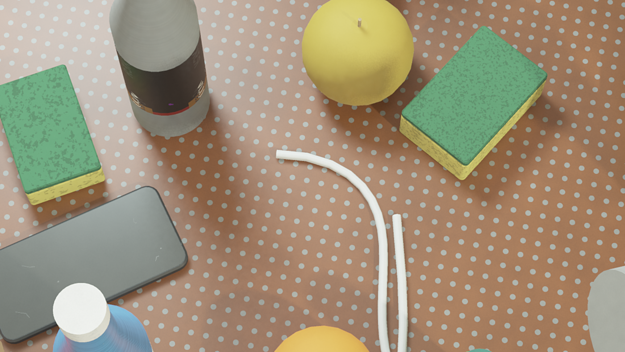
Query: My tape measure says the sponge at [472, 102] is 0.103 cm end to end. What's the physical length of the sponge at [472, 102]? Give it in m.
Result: That 0.103 cm doesn't fit this picture. I'd estimate 0.103 m.
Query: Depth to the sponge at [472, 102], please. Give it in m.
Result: 1.101 m
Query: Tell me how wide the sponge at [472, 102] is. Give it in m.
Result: 0.068 m
